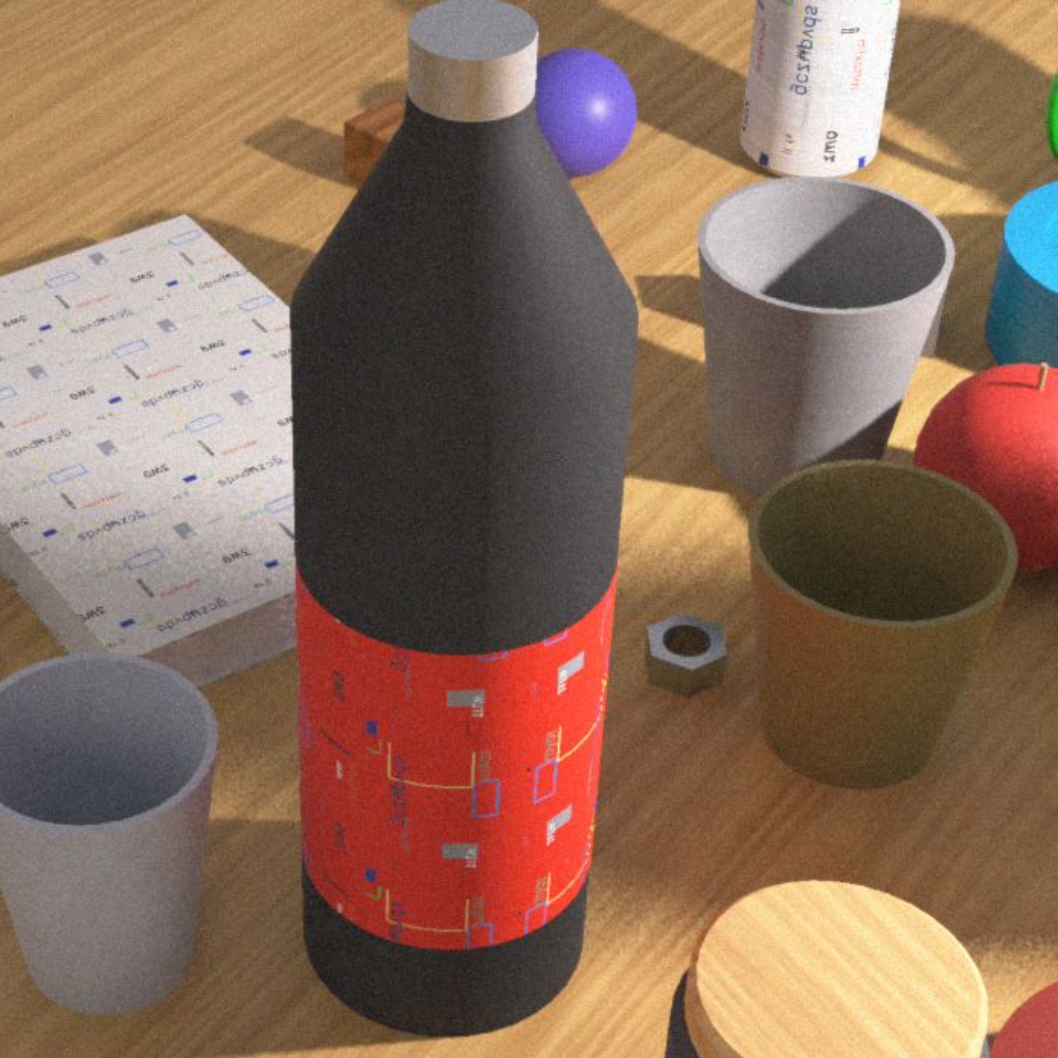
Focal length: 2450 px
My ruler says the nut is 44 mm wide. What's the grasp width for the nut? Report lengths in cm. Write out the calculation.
Actual span = 4.4 cm (given)
No estimate is needed, so the answer is 4.4 cm.
